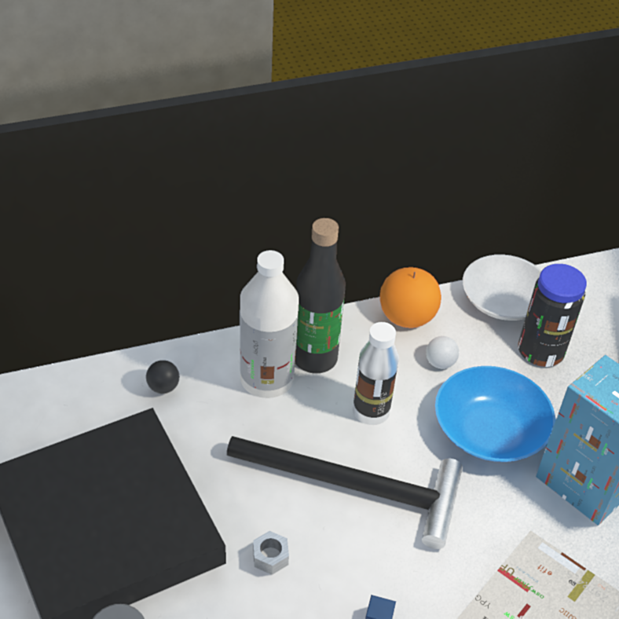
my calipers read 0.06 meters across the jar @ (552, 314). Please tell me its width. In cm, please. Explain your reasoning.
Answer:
True size = 6.0 cm, as given
Answer: 6.0 cm
